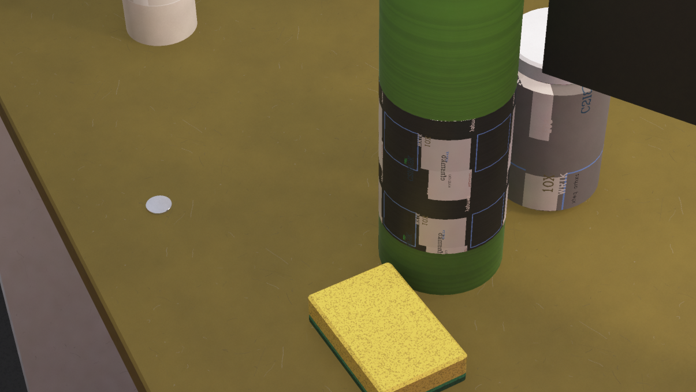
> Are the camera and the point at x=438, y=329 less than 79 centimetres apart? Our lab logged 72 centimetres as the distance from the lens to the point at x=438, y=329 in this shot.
yes
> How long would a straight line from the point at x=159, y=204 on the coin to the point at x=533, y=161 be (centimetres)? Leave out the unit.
21
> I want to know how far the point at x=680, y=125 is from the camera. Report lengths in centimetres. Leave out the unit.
86
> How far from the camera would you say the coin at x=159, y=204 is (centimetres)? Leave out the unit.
82
